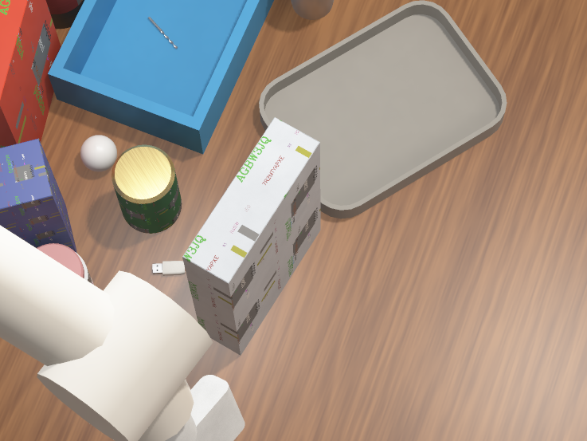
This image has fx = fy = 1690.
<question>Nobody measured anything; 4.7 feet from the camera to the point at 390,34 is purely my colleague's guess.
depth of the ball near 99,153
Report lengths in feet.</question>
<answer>6.7 feet</answer>
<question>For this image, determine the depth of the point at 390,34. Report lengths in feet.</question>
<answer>7 feet</answer>
